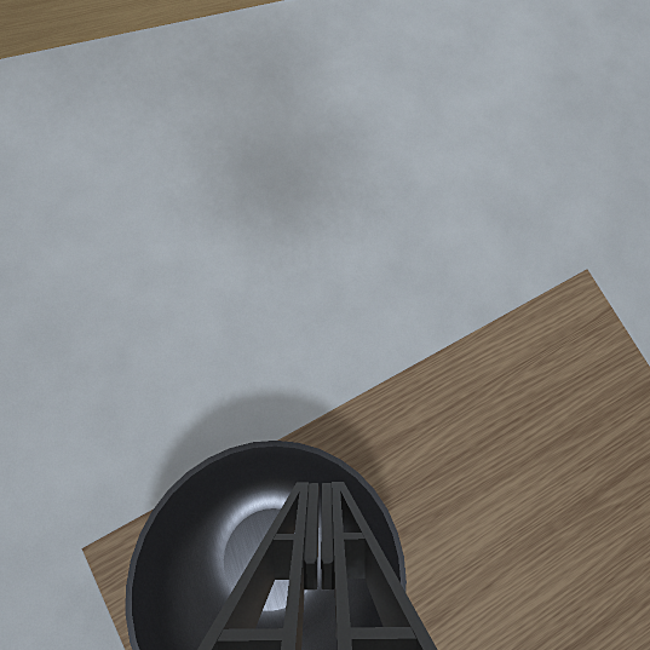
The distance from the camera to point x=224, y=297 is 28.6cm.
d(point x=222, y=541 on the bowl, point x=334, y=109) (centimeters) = 30.2
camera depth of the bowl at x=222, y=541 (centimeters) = 25.3
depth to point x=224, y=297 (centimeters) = 28.6
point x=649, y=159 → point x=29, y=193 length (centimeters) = 45.6
